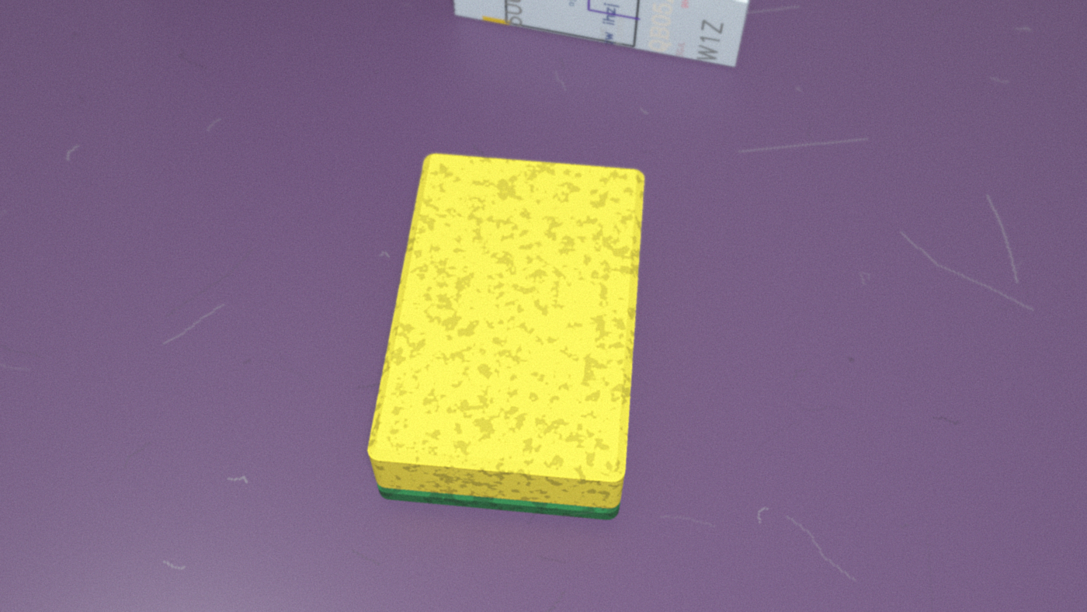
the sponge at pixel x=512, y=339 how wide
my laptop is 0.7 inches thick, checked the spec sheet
~2.2 inches
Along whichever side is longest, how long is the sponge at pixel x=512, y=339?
~3.5 inches
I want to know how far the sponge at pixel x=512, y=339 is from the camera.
~10.9 inches
